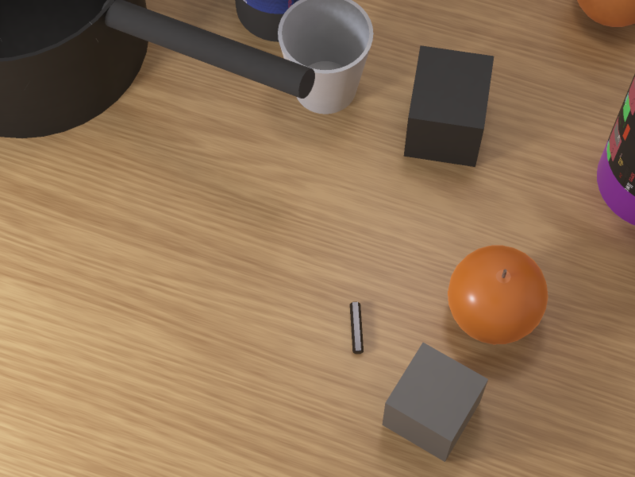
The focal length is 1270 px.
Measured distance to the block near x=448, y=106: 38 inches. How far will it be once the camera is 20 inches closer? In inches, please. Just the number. 18
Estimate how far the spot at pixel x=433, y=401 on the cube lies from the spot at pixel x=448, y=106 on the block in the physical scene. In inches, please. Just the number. 9.1
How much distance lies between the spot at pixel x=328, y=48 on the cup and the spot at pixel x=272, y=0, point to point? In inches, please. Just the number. 2.4
